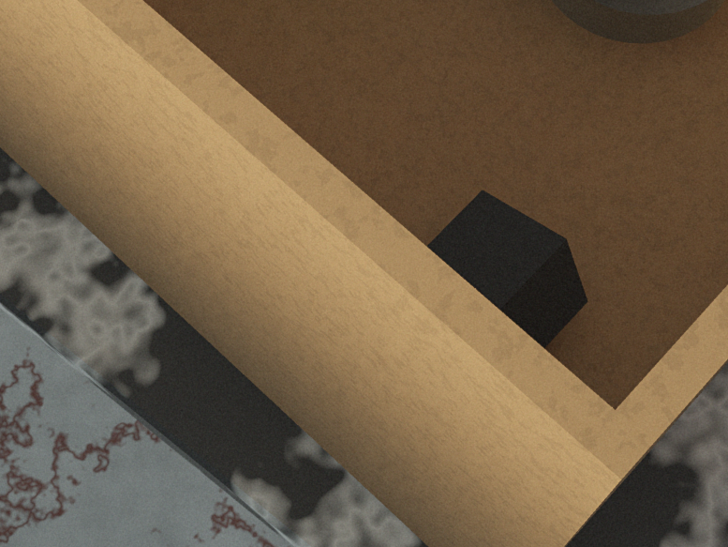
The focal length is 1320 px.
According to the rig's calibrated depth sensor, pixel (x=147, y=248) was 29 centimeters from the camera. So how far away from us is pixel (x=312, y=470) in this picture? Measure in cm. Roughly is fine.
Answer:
32
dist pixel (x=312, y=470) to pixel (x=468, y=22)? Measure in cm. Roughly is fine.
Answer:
13
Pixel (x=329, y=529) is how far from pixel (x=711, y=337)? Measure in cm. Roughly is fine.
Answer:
18
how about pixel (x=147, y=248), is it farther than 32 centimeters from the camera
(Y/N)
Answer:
N
